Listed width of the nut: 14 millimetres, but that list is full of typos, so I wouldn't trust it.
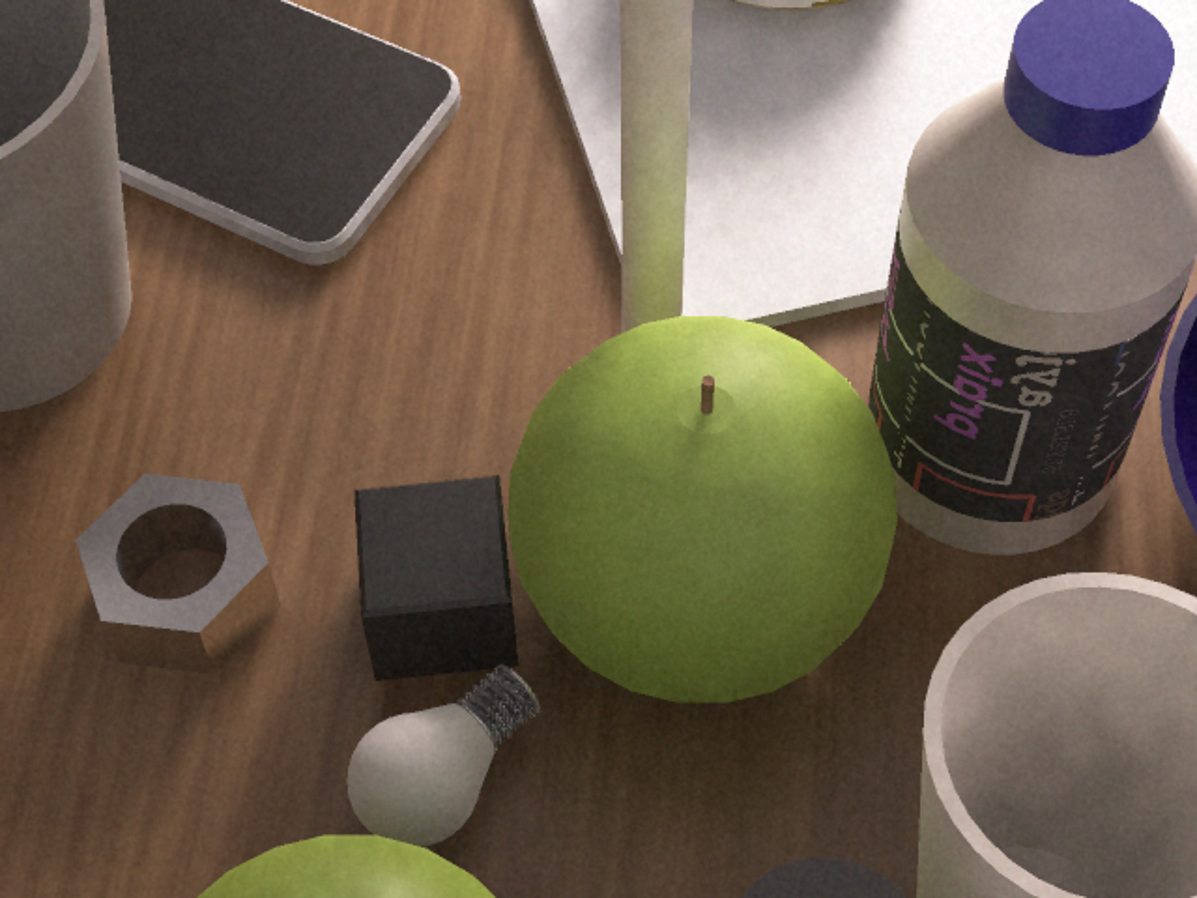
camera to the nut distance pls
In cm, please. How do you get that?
Physical size ~ 3.7 cm
Endpoints: (96, 601), (260, 546)
Apparent size = sqrt((260 - 96)**2 + (601 - 546)**2) = 173 px
Focal length ~ 2130 px
Depth = focal length * physical size / apparent size = 2130 * 3.7 / 173 = 45.6 cm
